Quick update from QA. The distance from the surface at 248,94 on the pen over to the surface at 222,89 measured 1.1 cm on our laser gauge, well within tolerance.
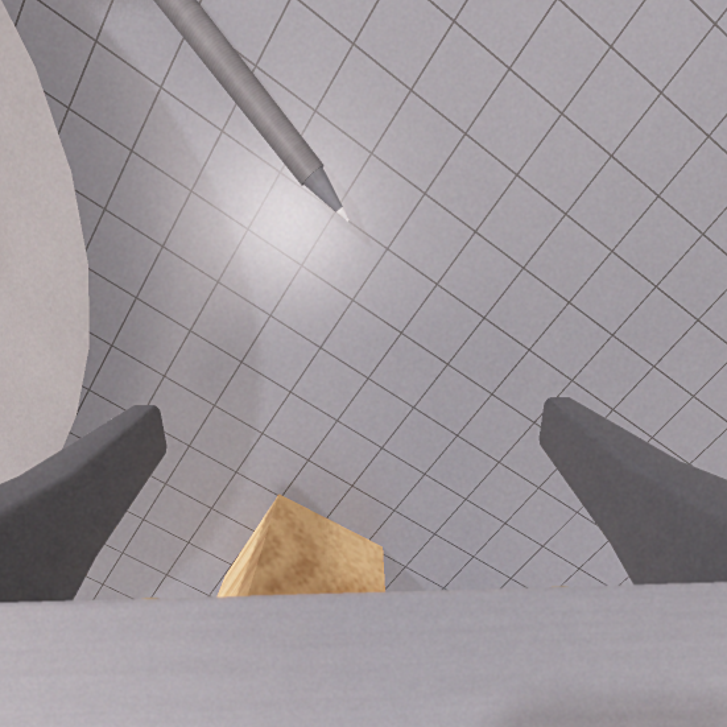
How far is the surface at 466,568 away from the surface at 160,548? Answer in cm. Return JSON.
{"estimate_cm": 10.2}

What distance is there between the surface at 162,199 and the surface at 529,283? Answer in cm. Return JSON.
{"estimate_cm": 9.7}

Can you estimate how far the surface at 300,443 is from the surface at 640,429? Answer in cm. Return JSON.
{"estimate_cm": 10.2}

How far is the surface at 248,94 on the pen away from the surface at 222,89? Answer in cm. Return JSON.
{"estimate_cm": 1.1}

